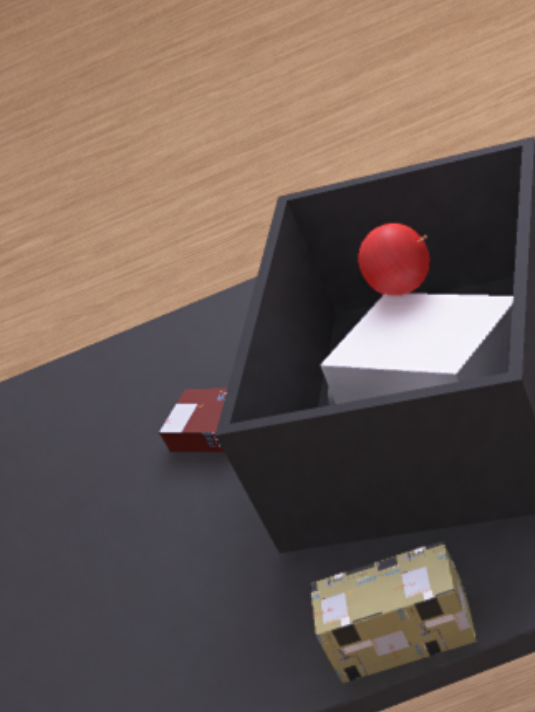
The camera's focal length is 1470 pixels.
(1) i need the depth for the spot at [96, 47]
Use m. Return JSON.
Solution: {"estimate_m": 4.73}
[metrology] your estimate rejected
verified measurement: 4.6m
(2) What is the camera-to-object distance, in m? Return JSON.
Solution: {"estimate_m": 4.6}
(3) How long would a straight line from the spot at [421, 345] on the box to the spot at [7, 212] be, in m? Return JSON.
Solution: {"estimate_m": 2.7}
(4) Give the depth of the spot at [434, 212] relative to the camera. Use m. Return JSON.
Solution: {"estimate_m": 1.62}
